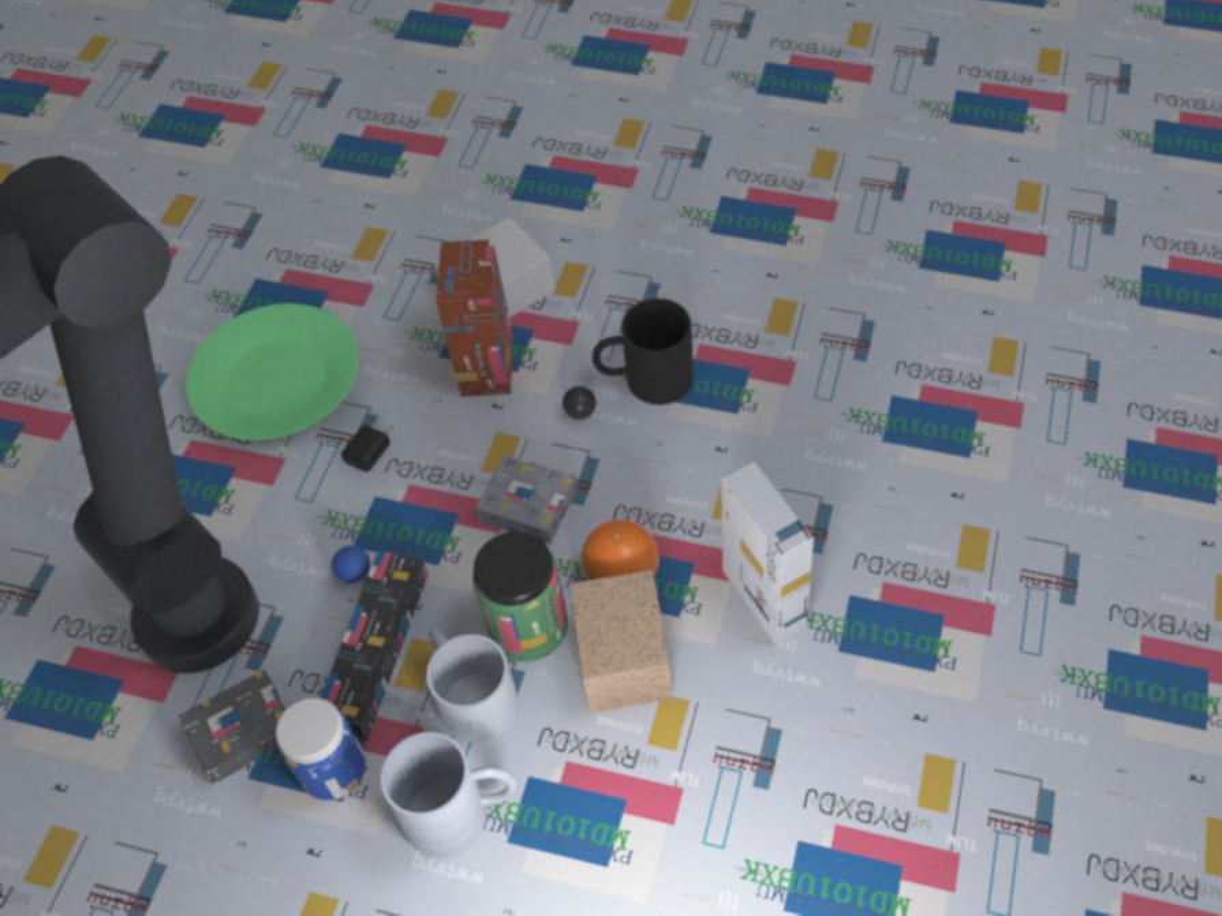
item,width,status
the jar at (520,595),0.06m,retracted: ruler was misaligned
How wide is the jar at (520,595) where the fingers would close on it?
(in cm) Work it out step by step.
Distance from the camera ~ 135.7 cm
Edges: (480, 606), (561, 586)
Size in pixels = sqrt((561 - 480)**2 + (606 - 586)**2) = 83 px
Focal length ~ 1420 px
Physical size = distance from the camera * size in pixels / focal length = 135.7 * 83 / 1420 = 7.9 cm
